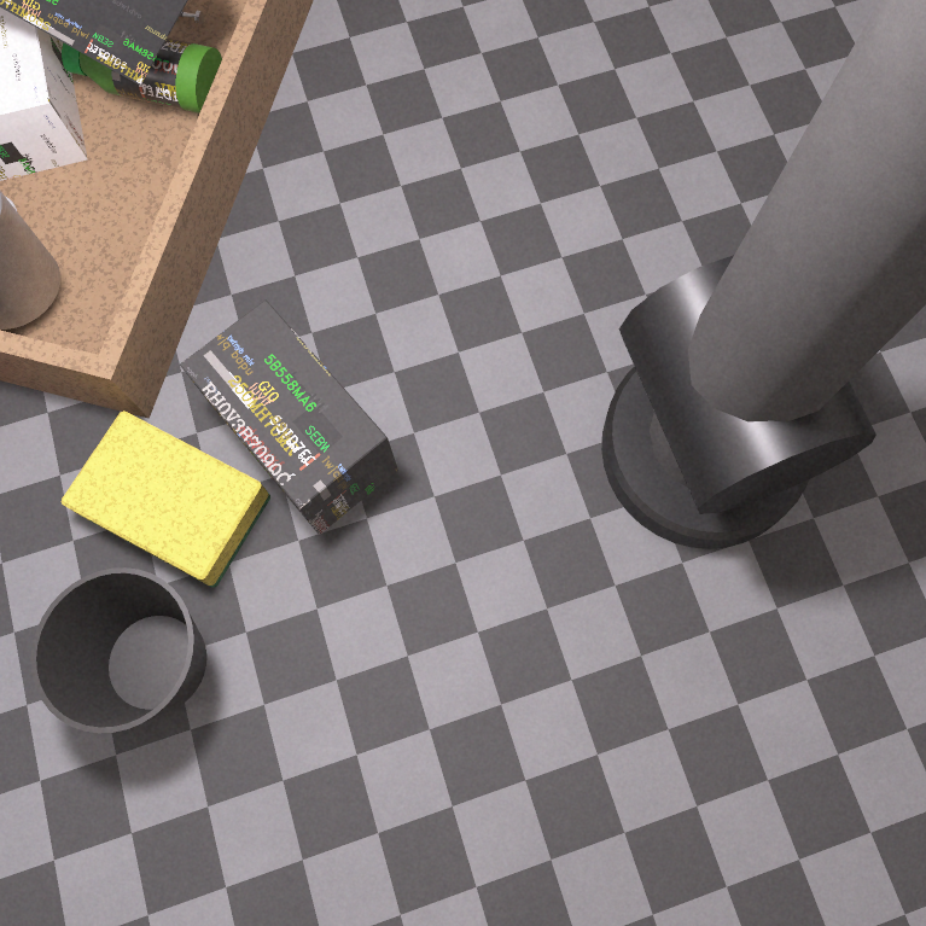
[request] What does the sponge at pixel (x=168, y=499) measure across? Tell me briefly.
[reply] Just about 69 millimetres.
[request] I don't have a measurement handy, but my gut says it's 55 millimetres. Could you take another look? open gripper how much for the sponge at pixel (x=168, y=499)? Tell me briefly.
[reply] My estimate is 69 millimetres.
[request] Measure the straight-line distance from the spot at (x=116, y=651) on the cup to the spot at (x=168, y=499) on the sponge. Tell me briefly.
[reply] Close to 99 millimetres.
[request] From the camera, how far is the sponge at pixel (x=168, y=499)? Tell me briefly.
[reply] Its depth is about 660 millimetres.
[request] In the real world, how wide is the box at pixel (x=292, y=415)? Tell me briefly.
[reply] It's about 66 millimetres across.
